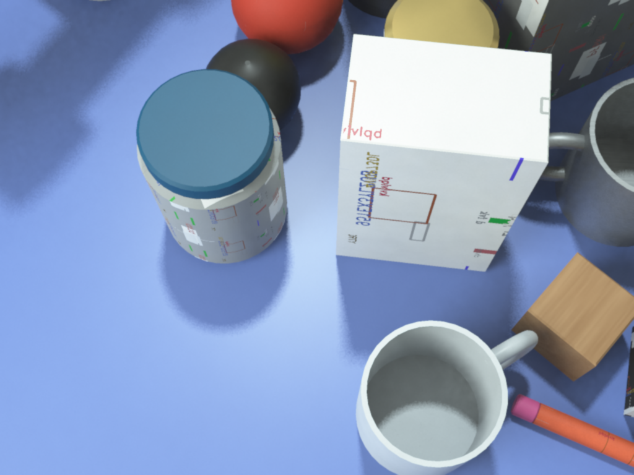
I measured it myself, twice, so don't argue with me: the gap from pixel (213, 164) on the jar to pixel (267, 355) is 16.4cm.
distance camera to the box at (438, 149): 46.1cm.
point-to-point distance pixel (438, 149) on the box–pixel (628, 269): 25.3cm.
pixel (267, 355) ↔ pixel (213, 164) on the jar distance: 16.4cm.
